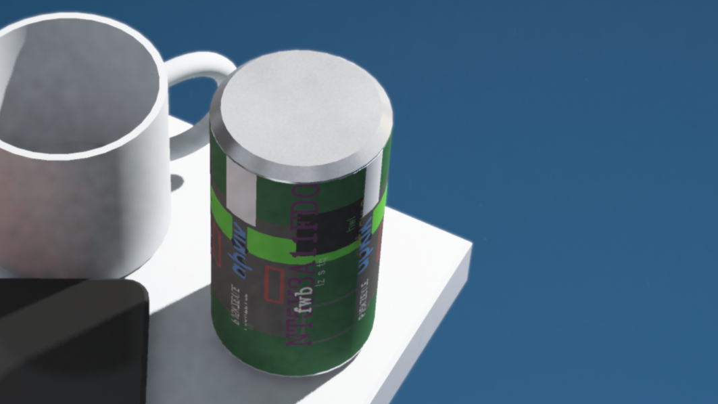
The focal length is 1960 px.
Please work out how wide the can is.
It's about 6.4 cm across.
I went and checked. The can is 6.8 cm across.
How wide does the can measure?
6.8 cm wide.
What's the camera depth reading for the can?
73.5 cm.
